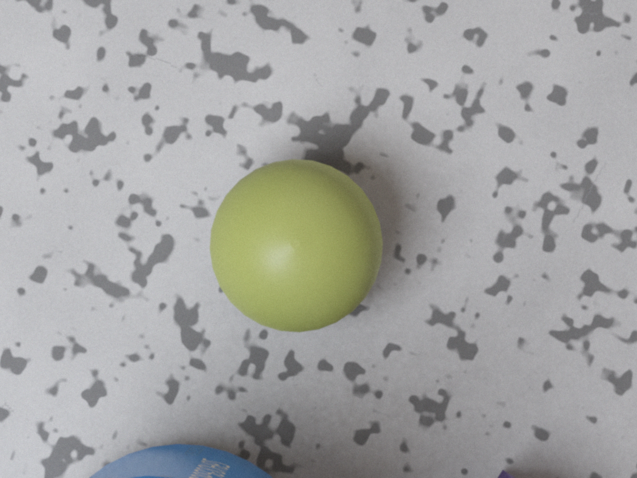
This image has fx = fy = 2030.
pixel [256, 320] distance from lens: 48.6 cm
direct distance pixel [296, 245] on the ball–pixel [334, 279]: 1.2 cm
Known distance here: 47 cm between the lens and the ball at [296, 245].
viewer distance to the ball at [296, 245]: 47 cm
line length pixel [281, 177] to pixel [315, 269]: 2.4 cm
